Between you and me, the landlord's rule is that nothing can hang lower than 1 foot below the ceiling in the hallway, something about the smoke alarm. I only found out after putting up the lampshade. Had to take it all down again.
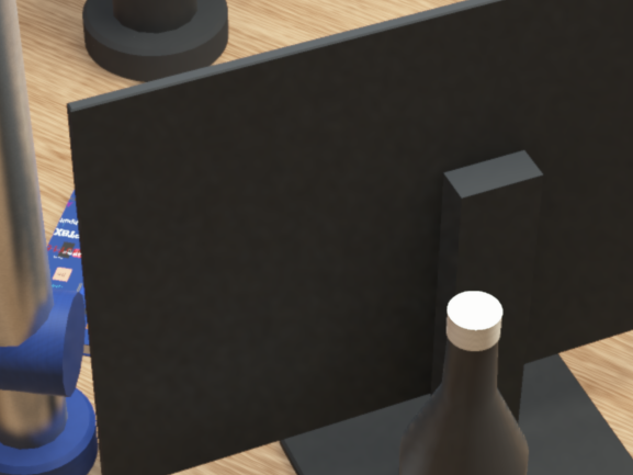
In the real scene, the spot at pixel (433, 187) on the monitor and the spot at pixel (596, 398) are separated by 1 foot, point to point.
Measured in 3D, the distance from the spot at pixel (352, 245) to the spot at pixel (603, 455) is 1 foot.
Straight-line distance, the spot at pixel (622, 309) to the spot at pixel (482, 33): 1 foot.
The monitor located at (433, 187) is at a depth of 4.4 feet.
